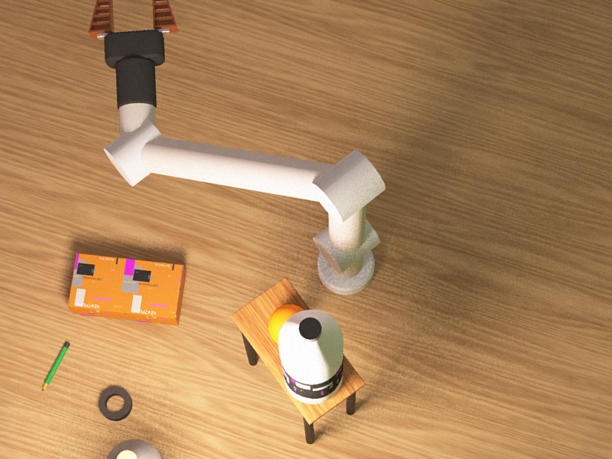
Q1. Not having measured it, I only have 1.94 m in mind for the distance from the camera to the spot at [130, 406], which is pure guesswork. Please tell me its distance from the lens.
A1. Around 2.66 m.

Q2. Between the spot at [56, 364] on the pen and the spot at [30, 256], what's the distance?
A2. Close to 0.2 m.

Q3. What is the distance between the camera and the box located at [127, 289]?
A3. Estimated at 2.68 m.

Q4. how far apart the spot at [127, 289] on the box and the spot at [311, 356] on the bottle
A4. It comes to 0.63 m.

